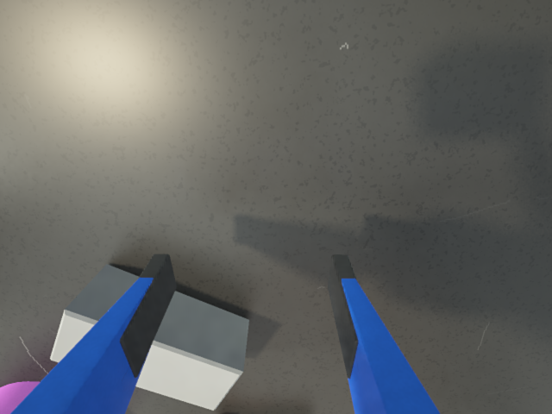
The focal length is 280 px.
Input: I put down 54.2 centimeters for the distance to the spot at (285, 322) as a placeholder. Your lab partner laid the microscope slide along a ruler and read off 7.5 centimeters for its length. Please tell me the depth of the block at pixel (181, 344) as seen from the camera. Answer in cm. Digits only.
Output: 14.1
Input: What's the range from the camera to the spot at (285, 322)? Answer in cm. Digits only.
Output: 18.1
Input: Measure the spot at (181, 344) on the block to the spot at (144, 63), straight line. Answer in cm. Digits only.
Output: 13.5
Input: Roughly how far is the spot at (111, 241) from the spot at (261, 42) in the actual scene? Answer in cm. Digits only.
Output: 13
